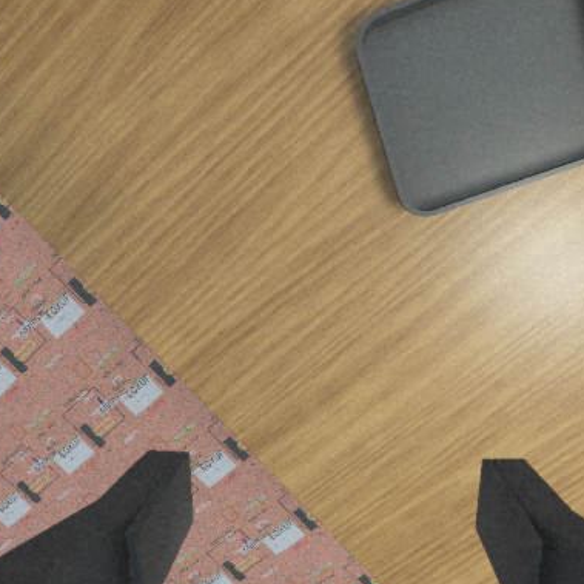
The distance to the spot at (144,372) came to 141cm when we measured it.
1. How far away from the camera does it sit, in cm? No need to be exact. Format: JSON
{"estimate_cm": 141}
